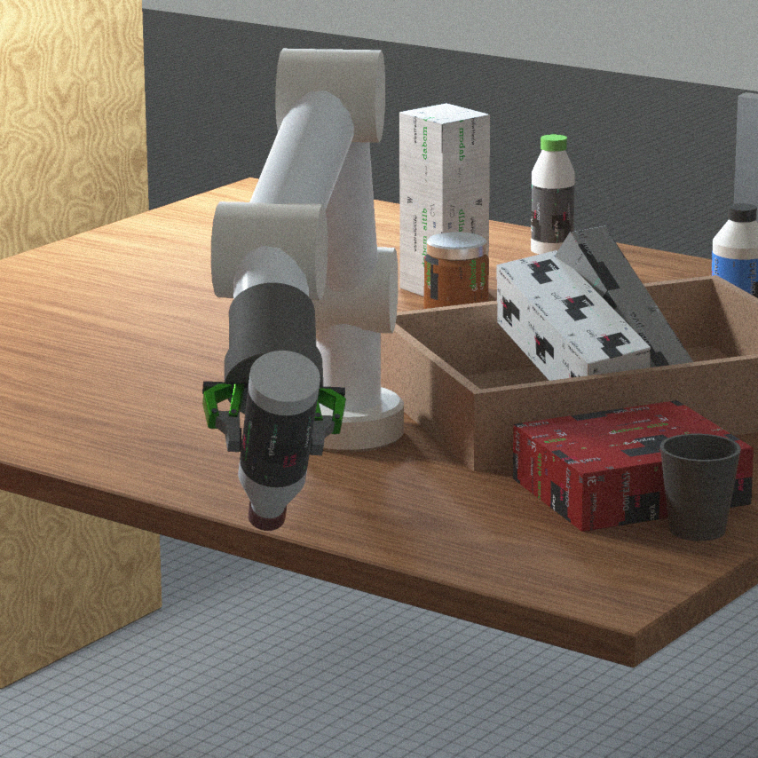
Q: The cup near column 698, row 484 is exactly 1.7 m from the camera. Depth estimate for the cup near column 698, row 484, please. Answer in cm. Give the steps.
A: Depth ≈ 170.0 cm, as given
No estimate is needed, so the answer is 170.0 cm.
